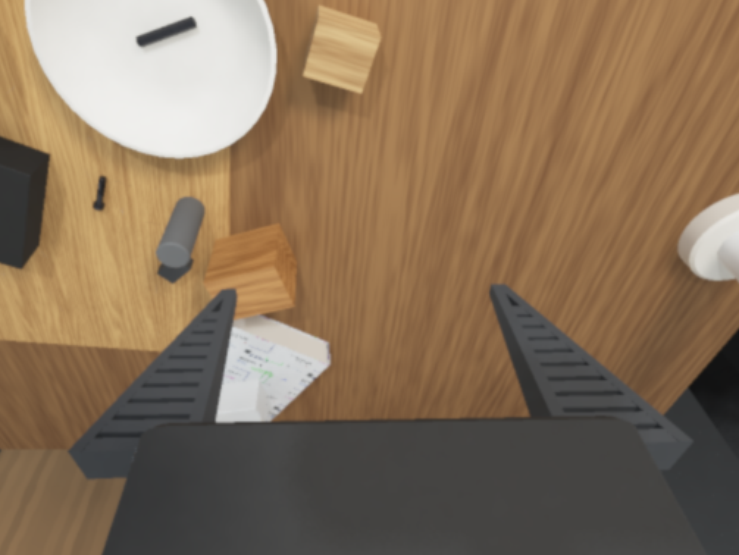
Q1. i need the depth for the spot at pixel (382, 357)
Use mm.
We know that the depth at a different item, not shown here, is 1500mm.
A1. Roughly 567mm

